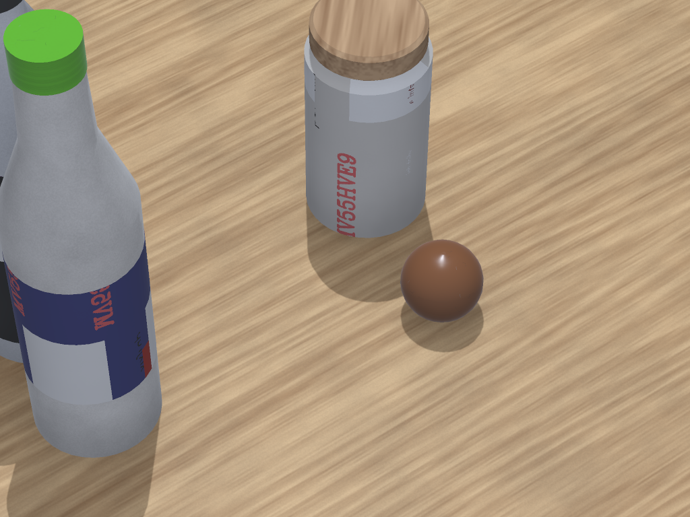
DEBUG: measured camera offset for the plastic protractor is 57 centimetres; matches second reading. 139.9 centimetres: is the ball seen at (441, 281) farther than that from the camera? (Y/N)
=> N
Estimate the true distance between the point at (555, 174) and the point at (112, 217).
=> Approx. 30.2 centimetres
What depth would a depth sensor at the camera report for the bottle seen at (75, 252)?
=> Approx. 78.9 centimetres
